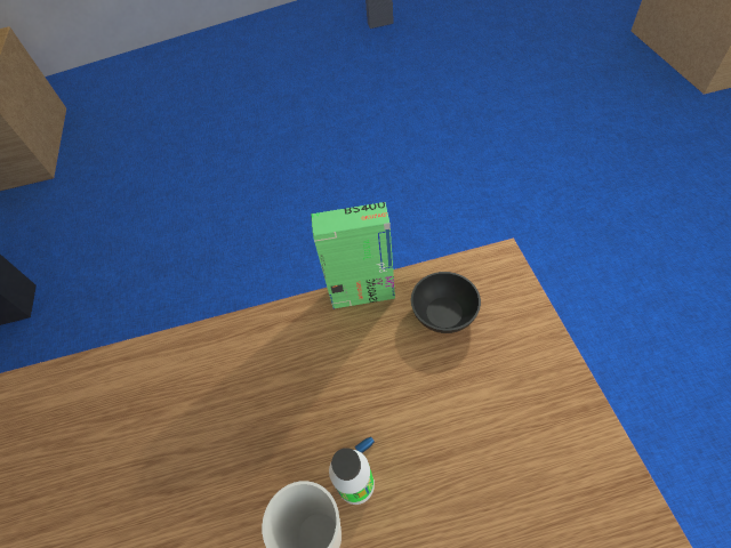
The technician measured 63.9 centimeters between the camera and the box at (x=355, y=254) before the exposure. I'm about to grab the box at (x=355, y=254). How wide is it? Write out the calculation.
Distance = 63.9 cm (your figure)
Edge pixels: (320, 261), (390, 250)
Size in the image = sqrt((390 - 320)**2 + (261 - 250)**2) = 71 px
Focal length ~ 480 px
Real size = distance * size in the image / focal length = 63.9 * 71 / 480 = 9.5 cm
